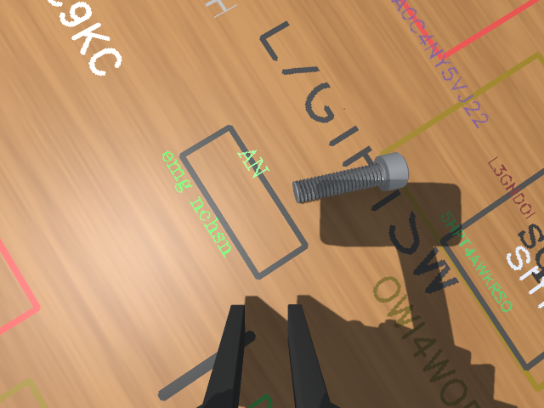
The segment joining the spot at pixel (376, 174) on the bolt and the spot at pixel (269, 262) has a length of 5.9 cm.
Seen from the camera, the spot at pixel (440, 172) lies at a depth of 15.2 cm.
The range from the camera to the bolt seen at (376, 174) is 13.8 cm.
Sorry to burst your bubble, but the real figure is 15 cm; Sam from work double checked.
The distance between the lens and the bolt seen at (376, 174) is 15 cm.
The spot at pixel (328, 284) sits 15.7 cm from the camera.
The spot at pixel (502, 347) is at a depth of 16 cm.
